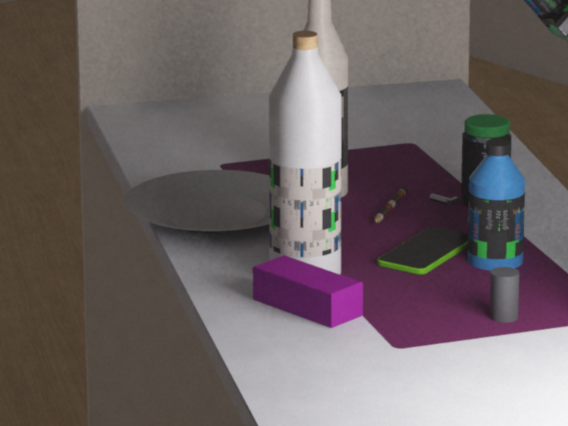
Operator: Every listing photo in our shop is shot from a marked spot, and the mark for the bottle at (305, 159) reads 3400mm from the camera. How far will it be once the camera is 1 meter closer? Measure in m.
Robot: 2.4 meters.
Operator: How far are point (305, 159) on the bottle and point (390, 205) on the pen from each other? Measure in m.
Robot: 0.33 meters.
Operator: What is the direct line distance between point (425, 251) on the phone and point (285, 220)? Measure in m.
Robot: 0.21 meters.
